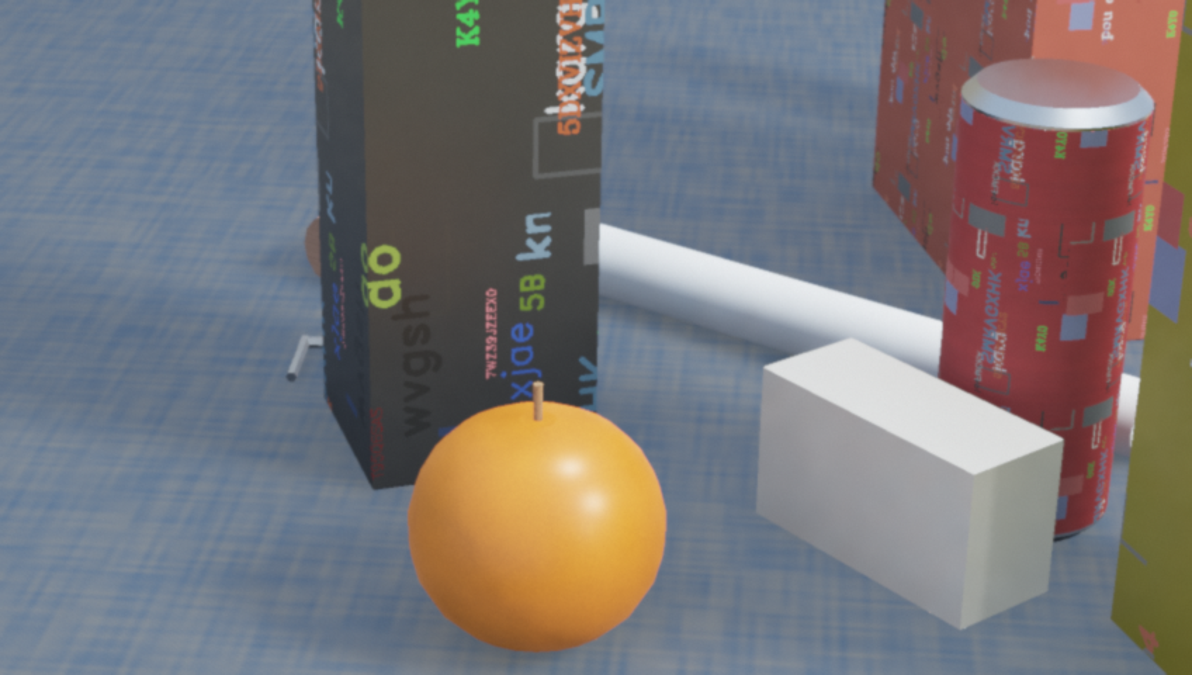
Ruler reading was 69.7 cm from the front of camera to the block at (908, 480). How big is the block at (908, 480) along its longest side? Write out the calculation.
Distance from the camera = 69.7 cm (from the question)
Opposite edges: (761, 414), (1050, 553)
Size in the image = sqrt((1050 - 761)^2 + (553 - 414)^2) = 321 px
Focal length ≈ 2440 px
Actual size = distance from the camera * size in the image / focal length = 69.7 * 321 / 2440 = 9.2 cm
